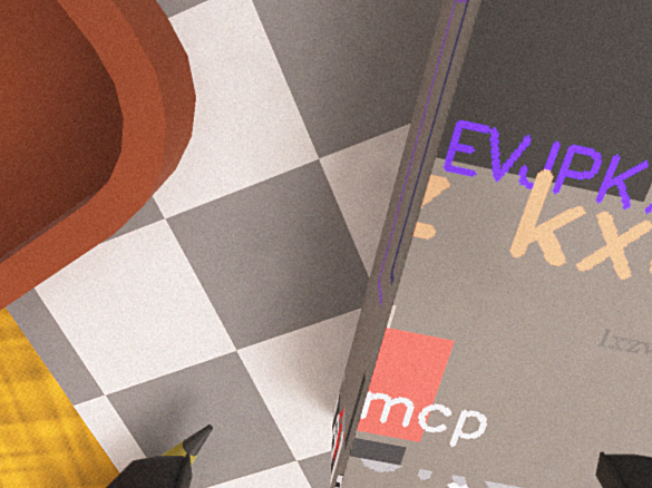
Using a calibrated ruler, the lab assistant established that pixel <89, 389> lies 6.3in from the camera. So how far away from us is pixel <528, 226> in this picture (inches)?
~4.2in

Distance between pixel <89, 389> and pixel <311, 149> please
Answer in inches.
~3.4in

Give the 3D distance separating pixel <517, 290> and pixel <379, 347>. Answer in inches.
~1.1in

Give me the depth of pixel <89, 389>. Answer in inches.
6.3in

